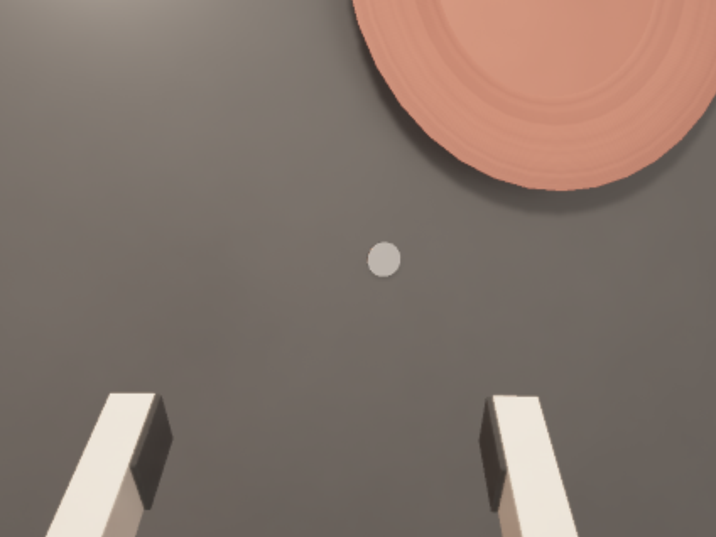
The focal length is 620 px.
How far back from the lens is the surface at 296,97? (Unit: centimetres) 30.3cm.
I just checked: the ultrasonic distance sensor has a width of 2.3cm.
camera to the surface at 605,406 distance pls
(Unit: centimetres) 38.4cm.
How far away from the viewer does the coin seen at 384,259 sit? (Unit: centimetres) 32.6cm.
